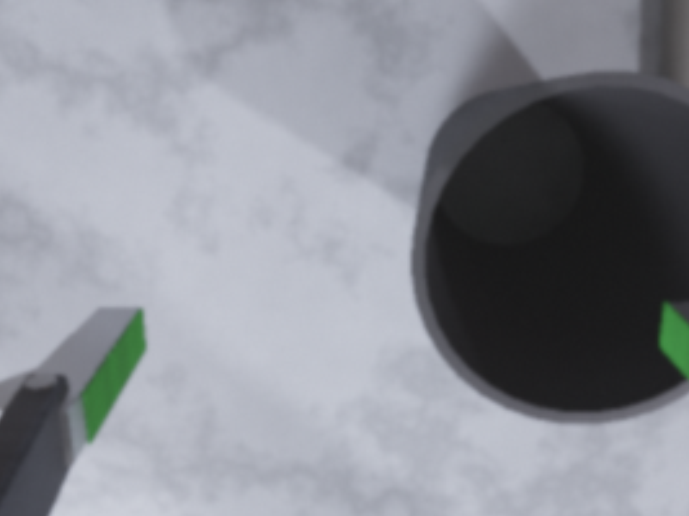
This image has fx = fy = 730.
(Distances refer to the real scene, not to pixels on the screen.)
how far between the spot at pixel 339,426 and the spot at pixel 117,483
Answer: 8.8 cm.
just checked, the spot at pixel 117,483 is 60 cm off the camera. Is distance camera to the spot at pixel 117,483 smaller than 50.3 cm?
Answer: No.
